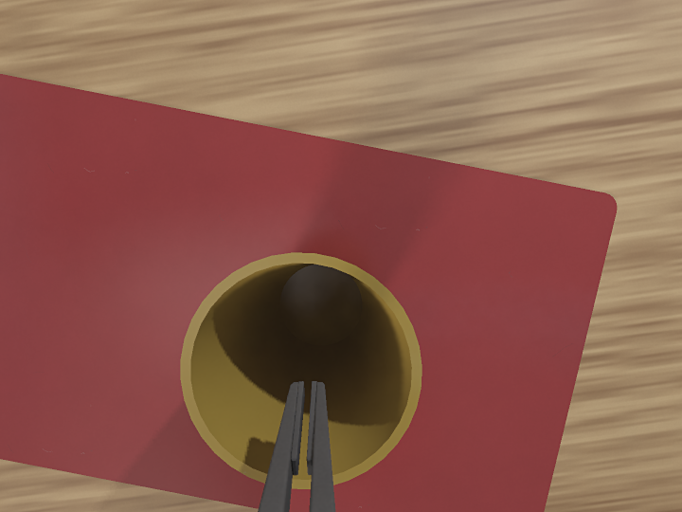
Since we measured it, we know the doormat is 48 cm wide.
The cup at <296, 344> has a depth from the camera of 23.5 cm.
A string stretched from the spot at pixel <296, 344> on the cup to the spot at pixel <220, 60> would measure 15.2 cm.
